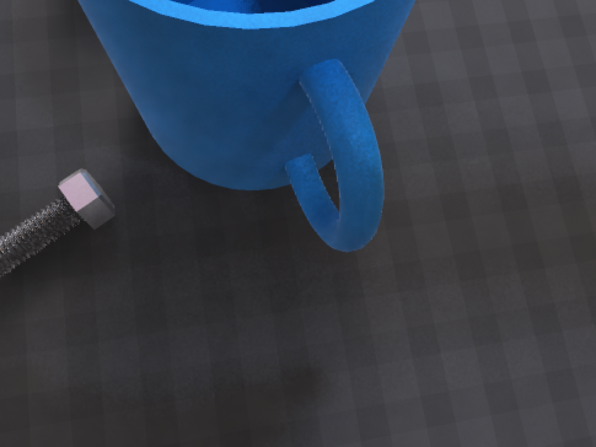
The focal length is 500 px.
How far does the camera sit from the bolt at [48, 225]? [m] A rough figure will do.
0.17 metres
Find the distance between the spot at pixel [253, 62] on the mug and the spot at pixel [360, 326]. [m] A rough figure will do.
0.12 metres
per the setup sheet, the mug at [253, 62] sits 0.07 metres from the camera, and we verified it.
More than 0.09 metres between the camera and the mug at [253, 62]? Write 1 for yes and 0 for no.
0
